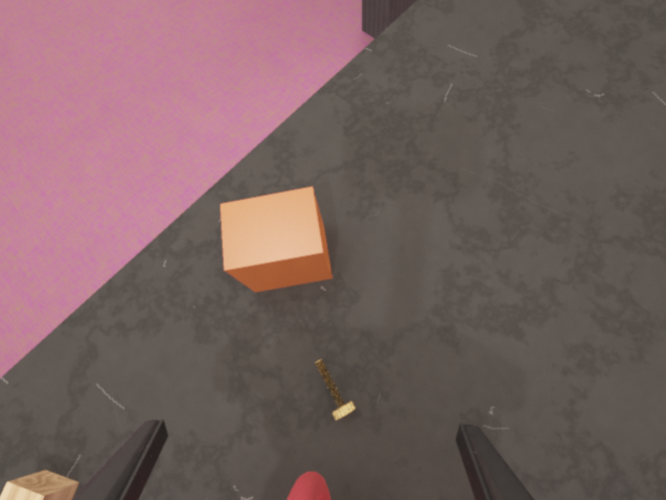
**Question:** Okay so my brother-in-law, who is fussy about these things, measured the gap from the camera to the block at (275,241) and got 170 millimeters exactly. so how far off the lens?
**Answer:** That's 170 millimeters.

